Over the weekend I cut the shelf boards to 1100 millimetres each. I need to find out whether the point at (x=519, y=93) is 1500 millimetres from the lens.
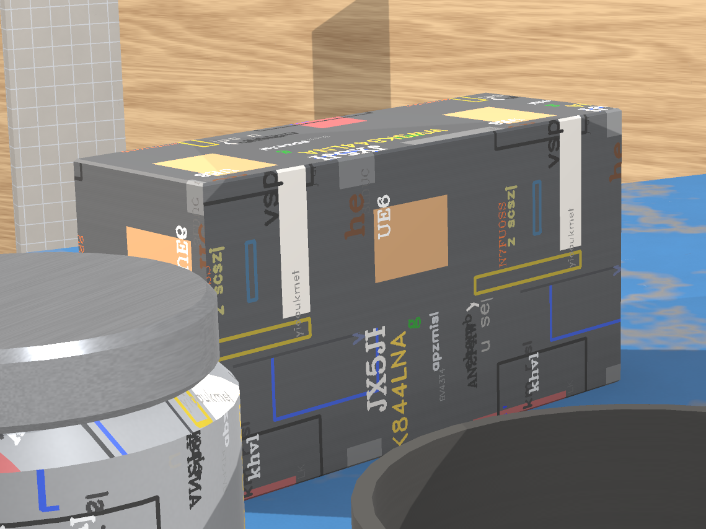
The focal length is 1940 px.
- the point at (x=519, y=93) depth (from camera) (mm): 3889
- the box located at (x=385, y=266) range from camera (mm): 573
